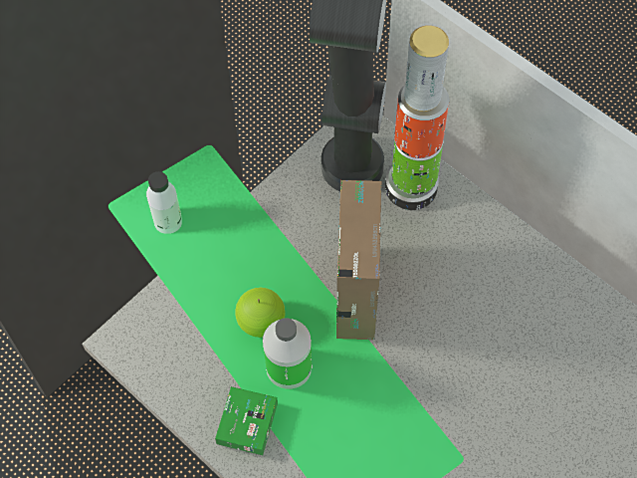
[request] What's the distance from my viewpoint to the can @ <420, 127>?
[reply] Close to 1.67 meters.
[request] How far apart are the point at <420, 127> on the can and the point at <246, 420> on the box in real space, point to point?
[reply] Close to 0.49 meters.
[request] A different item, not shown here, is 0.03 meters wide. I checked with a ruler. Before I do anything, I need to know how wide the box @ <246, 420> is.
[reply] About 0.07 meters.
